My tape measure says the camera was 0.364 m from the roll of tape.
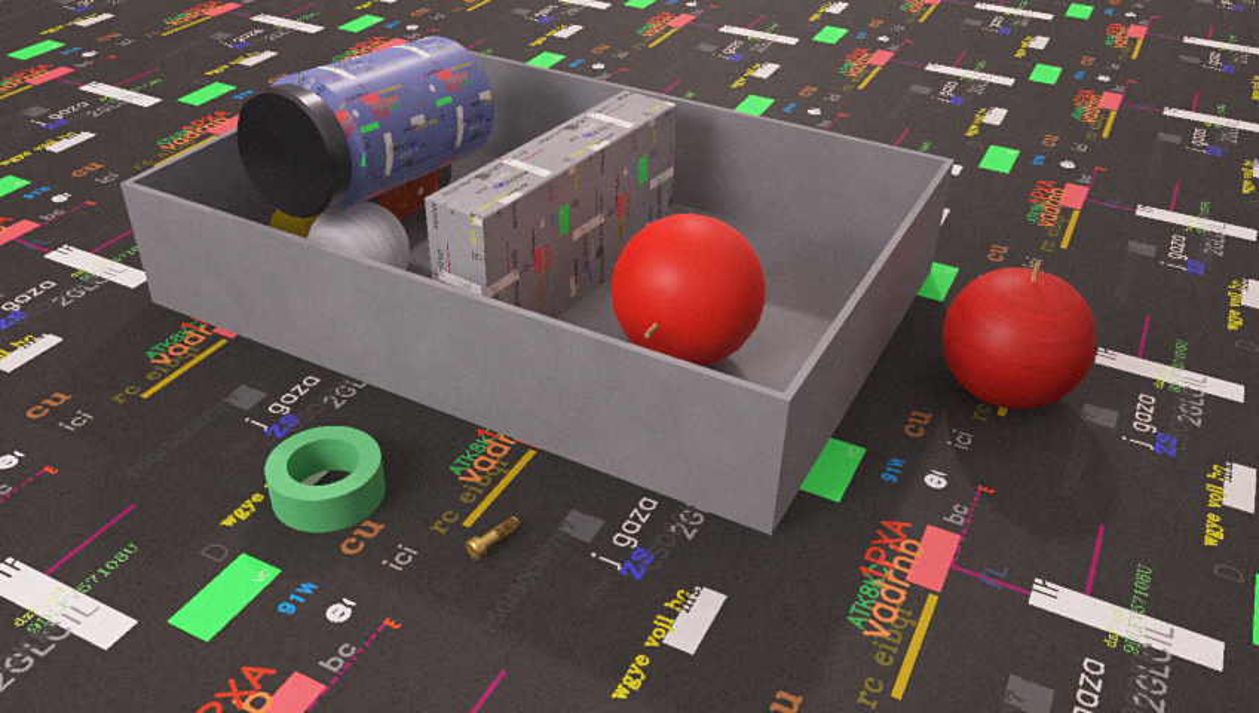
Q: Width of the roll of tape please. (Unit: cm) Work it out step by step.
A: Depth ≈ 36.4 cm, as given
Opposite edges: (269, 490), (382, 467)
Size in pixels = √((382 − 269)² + (490 − 467)²) = 115 px
Focal length ≈ 1100 px
Physical size = depth × size in pixels / focal length = 36.4 × 115 / 1100 = 3.8 cm
